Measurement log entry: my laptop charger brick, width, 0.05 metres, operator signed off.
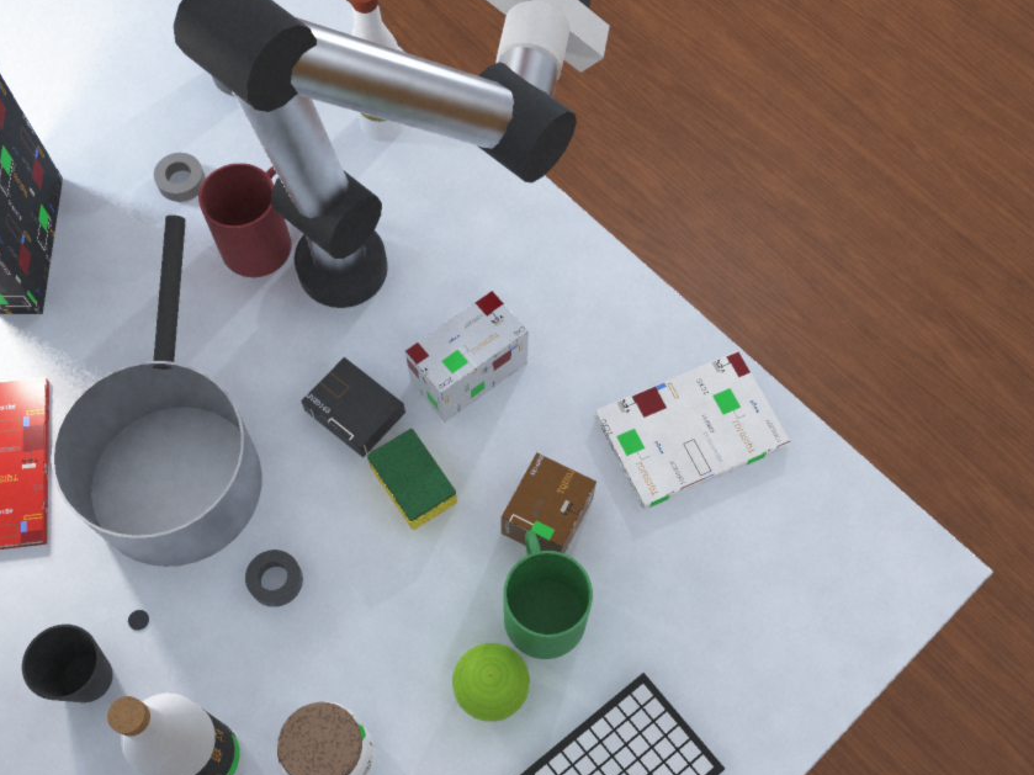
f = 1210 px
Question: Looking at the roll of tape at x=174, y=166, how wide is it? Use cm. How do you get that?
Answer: Distance from the camera ≈ 149.4 cm
Opposite edges: (158, 187), (201, 166)
Apparent size = √((201 - 158)² + (187 - 166)²) = 48 px
True size = distance from the camera · apparent size / focal length = 149.4 · 48 / 1210 = 5.9 cm
